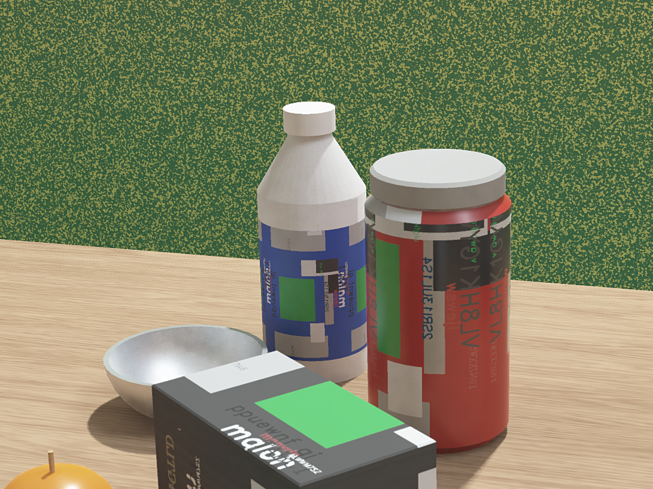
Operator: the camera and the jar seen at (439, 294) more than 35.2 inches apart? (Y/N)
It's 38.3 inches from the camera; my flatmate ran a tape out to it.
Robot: Y.
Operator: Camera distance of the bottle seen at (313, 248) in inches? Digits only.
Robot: 43.1
